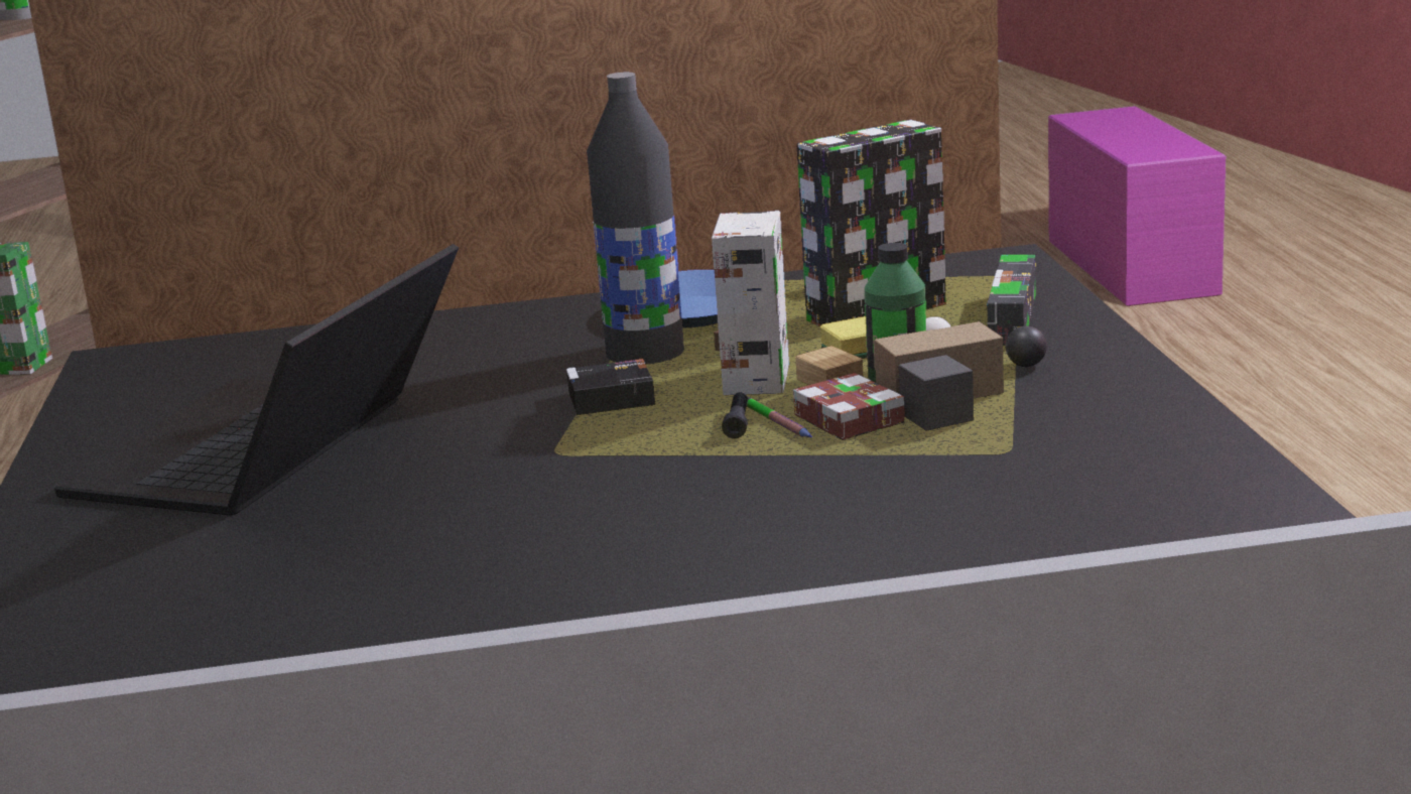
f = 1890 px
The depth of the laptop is 1.8 metres.
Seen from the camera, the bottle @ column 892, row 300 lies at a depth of 1.9 metres.
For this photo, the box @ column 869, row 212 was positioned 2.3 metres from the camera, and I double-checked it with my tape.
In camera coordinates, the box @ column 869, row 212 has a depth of 2.3 metres.
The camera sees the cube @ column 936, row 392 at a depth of 2 metres.
